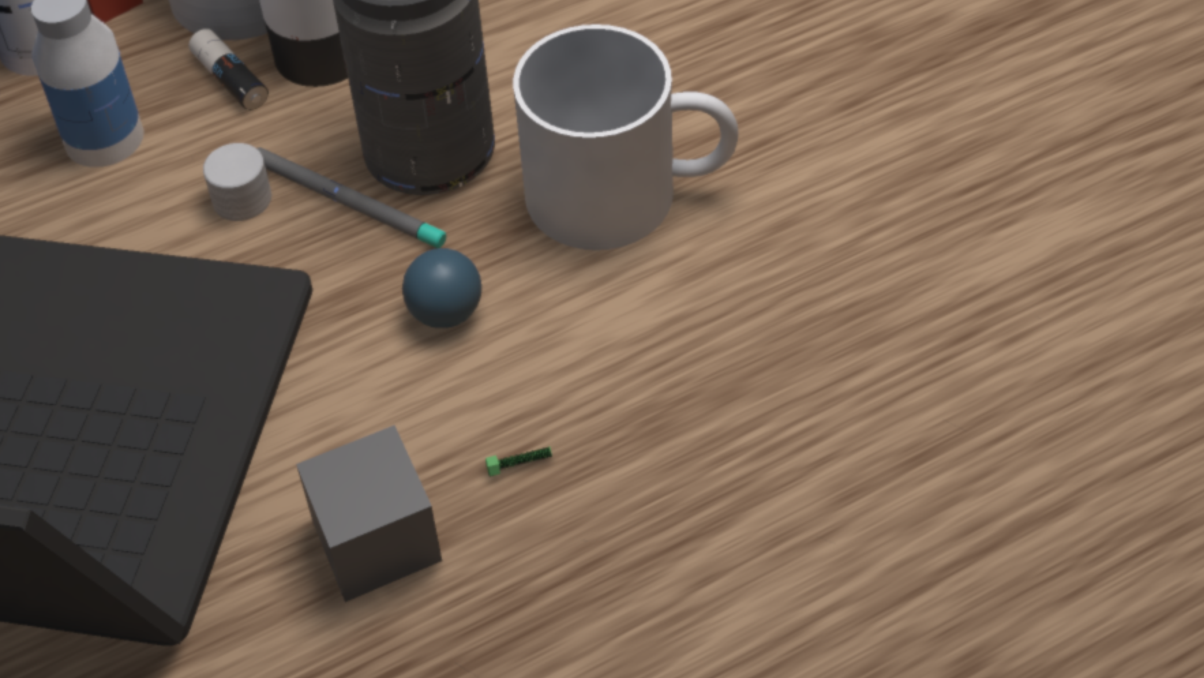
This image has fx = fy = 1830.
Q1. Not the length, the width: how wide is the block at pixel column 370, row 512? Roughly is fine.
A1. My estimate is 5 cm.

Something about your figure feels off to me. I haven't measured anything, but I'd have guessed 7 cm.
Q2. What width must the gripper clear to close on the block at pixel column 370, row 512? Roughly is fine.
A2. 5 cm, roughly.

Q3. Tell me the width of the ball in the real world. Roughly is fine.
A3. Probably around 4 cm.

